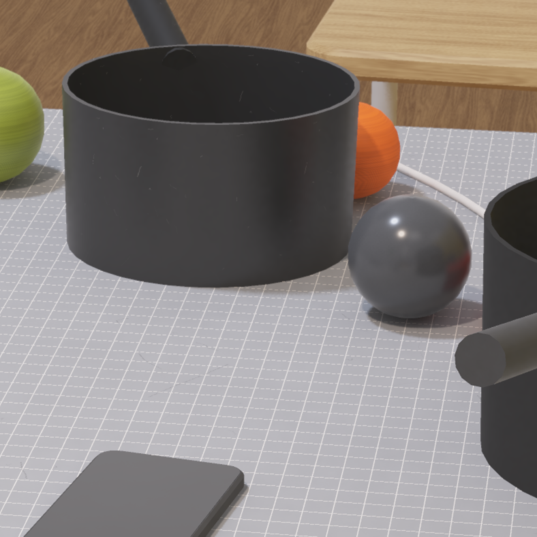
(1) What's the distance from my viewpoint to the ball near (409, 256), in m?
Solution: About 1.6 metres
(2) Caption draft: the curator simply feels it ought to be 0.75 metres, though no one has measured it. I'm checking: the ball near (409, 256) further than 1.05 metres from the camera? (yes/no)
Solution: Yes
